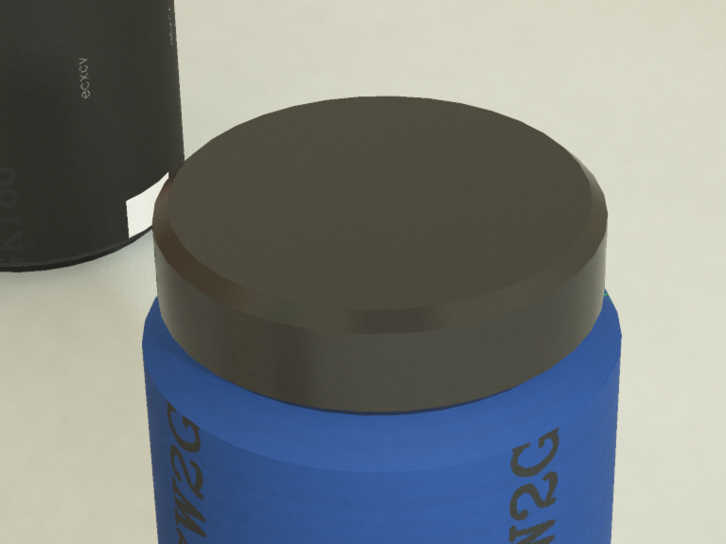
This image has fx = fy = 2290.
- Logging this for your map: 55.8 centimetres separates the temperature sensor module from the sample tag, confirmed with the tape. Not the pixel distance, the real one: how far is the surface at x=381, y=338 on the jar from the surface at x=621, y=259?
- They're about 27 centimetres apart.
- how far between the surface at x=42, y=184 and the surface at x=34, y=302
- Just about 2.7 centimetres.
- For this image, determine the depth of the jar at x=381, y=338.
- I'd say 26.4 centimetres.
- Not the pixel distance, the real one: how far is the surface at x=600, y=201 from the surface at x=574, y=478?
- 3.5 centimetres
